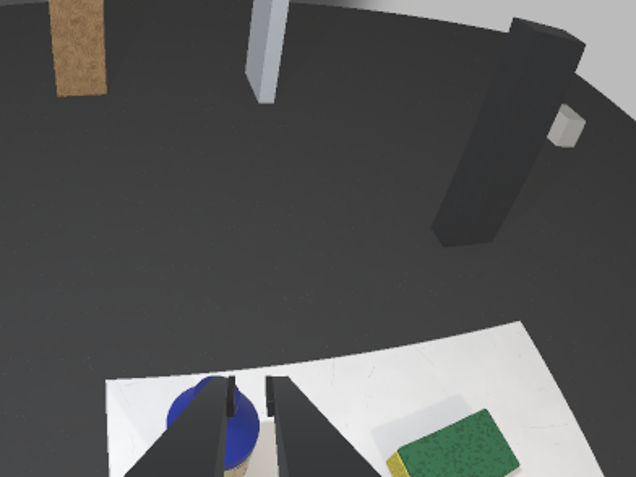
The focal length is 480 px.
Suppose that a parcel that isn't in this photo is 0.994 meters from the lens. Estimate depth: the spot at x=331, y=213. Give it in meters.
2.041 meters
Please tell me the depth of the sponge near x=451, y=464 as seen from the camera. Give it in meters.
0.401 meters
